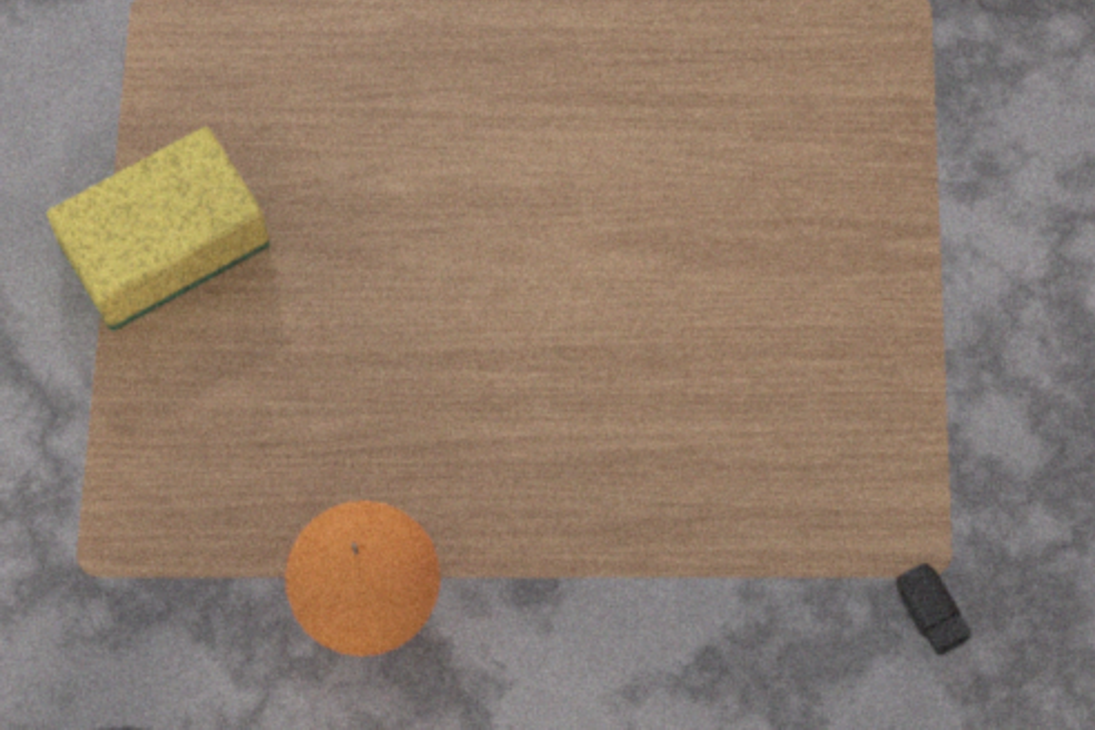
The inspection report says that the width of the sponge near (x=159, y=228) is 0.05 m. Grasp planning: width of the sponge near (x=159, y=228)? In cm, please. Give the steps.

Actual span ≈ 5.0 cm (as stated)
No estimate is needed, so the answer is 5.0 cm.
